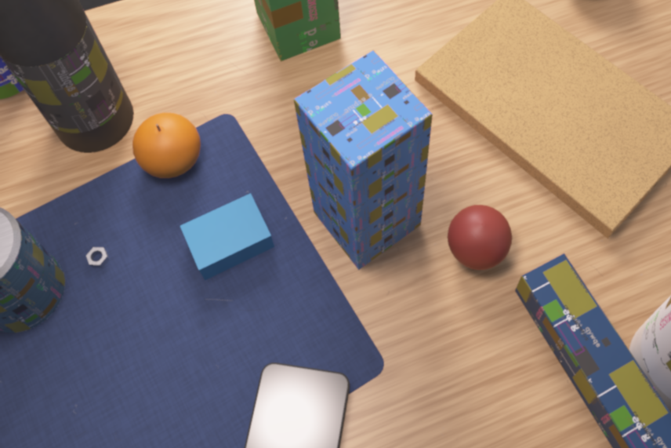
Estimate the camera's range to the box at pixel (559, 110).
31.1 inches
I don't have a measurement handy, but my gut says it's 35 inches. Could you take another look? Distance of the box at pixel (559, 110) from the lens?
31.1 inches
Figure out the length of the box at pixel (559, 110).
9.6 inches
